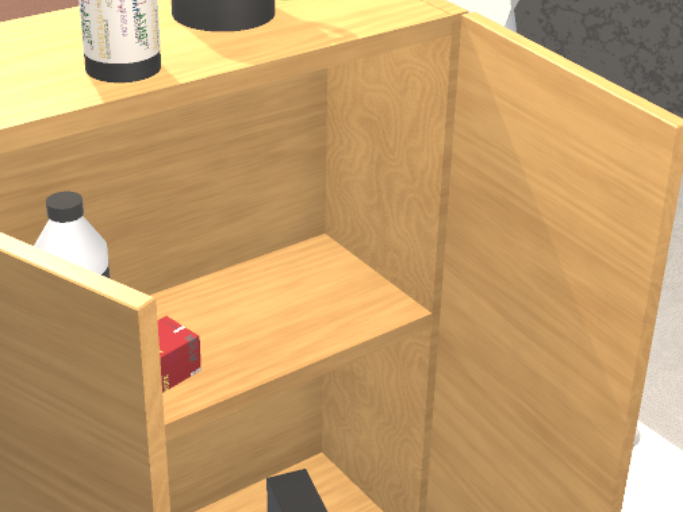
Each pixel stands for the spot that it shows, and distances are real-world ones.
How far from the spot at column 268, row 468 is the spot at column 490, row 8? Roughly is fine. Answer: The vector from the spot at column 490, row 8 to the spot at column 268, row 468 has a length of 23 inches.
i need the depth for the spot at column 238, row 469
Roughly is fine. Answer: The distance between the lens and the spot at column 238, row 469 is 54 inches.
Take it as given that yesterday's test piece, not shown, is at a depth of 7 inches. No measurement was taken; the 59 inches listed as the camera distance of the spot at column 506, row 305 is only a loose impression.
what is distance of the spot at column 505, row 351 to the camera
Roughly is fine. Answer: In camera coordinates, the spot at column 505, row 351 has a depth of 43 inches.
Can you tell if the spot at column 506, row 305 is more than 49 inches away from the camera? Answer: No.
